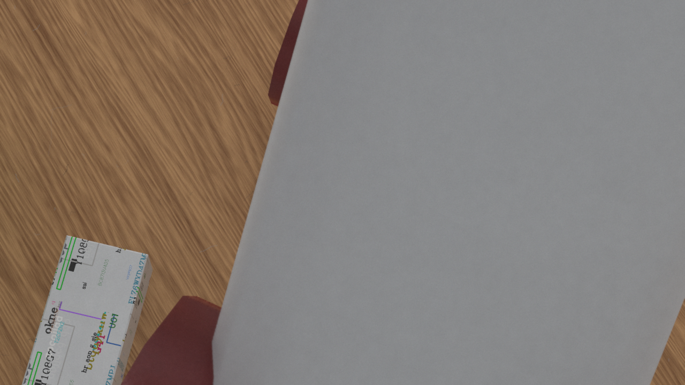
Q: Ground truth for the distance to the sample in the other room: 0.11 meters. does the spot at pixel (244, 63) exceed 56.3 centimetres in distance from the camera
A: yes
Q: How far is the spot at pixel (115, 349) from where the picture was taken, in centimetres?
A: 61.4 centimetres
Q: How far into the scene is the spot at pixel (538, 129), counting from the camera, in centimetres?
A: 17.1 centimetres
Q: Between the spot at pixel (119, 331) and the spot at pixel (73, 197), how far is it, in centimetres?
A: 9.4 centimetres
